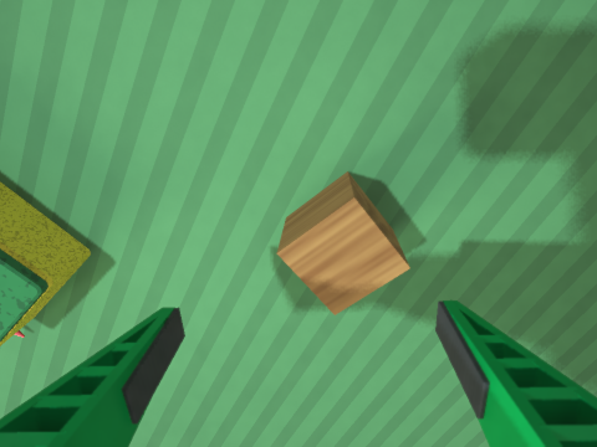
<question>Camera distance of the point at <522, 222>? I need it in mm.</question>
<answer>166</answer>
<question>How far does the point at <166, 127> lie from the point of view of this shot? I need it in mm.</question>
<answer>160</answer>
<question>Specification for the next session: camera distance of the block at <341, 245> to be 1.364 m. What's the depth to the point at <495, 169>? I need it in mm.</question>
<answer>157</answer>
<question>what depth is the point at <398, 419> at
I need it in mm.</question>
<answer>224</answer>
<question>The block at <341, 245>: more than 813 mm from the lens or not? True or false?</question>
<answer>False</answer>
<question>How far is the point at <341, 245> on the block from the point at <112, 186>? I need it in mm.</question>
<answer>116</answer>
